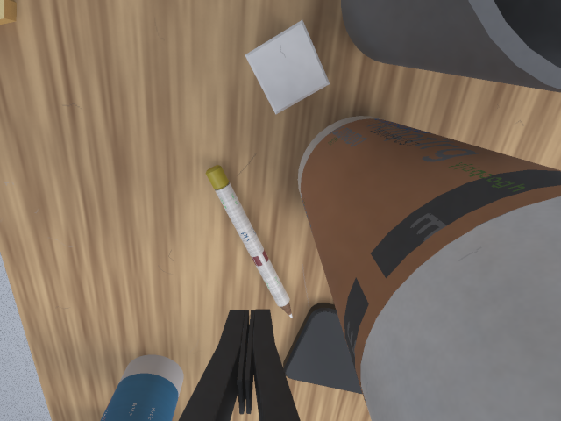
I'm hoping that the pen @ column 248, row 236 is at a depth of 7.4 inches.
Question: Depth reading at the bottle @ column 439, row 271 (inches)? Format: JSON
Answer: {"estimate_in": 1.8}

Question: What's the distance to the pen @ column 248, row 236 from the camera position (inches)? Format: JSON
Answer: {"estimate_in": 6.7}

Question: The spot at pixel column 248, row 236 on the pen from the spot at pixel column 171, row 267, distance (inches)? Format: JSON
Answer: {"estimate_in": 2.3}

